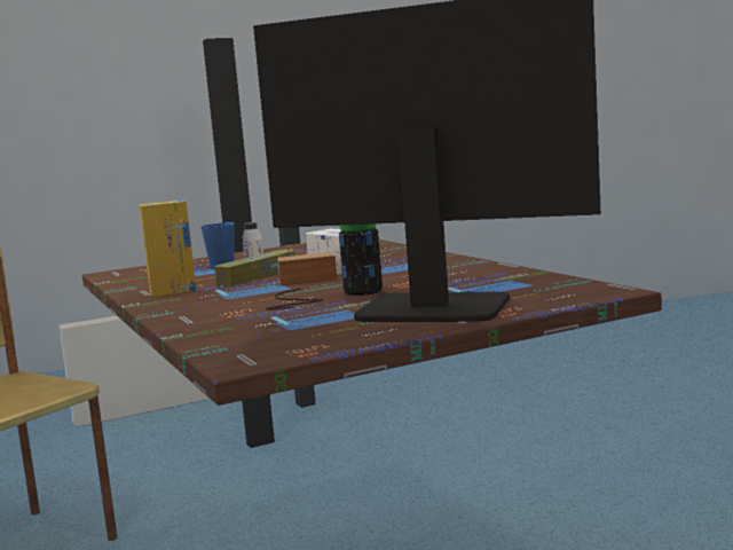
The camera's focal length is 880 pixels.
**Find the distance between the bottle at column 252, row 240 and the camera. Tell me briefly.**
Estimated at 1.99 metres.

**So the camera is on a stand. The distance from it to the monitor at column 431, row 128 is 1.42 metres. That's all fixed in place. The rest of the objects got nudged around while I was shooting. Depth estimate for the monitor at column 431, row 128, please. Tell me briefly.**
That's 1.42 metres.

